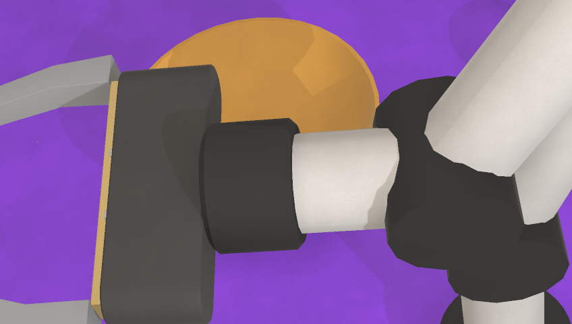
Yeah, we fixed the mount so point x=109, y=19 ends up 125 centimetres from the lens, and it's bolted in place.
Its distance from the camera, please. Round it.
125 centimetres

